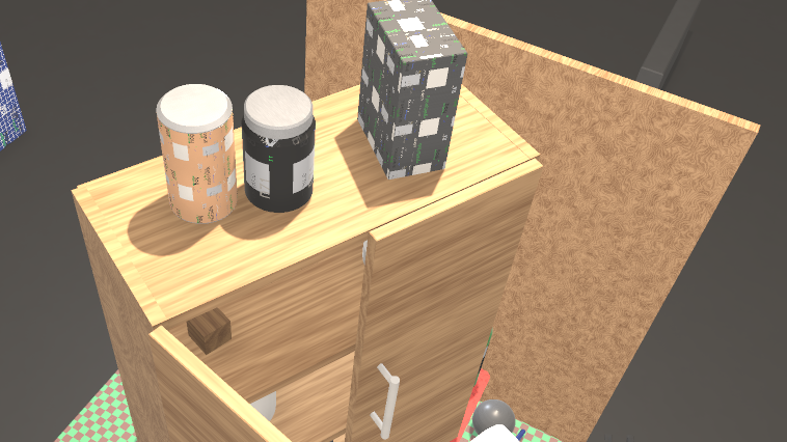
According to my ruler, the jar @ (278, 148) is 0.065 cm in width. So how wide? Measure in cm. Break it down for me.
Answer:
0.065 cm can't be right, so I'll go by the picture.
Distance from the camera ≈ 77.5 cm
Endpoints: (243, 148), (314, 148)
Size in pixels = 314 - 243 = 71 px
Focal length ≈ 840 px
True size = distance from the camera · size in pixels / focal length = 77.5 · 71 / 840 = 6.6 cm
